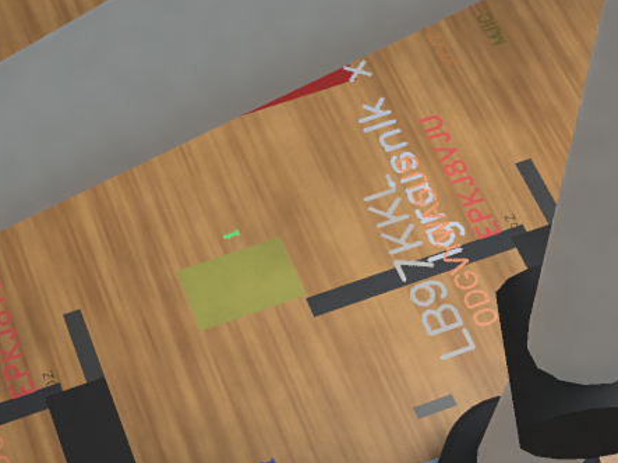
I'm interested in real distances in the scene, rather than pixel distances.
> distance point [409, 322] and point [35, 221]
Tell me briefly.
Close to 21 centimeters.
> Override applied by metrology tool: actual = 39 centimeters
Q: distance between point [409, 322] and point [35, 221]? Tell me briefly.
According to the information above, 39 centimeters.
